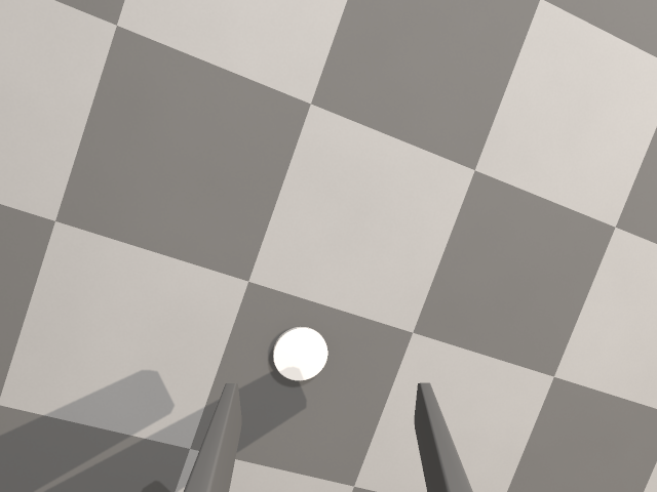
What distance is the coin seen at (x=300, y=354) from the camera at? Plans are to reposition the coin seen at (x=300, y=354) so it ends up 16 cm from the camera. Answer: 16.4 cm
